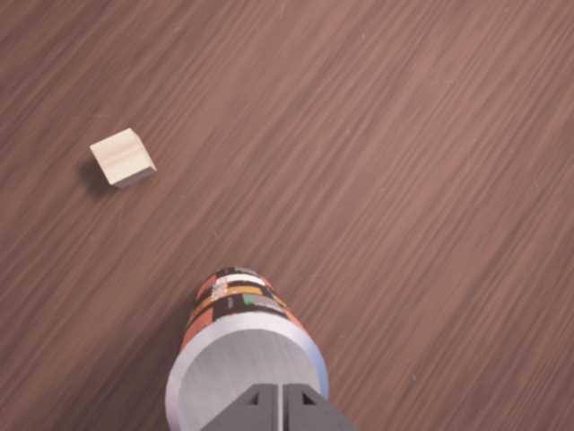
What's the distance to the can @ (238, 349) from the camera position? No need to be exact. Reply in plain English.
Roughly 12 cm.
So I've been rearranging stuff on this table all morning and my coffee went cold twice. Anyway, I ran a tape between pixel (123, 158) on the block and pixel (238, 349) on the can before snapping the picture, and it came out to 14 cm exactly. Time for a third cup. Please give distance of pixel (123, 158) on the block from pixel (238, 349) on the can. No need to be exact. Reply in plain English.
14 cm
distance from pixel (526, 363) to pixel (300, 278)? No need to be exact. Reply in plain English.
It comes to 18 cm.
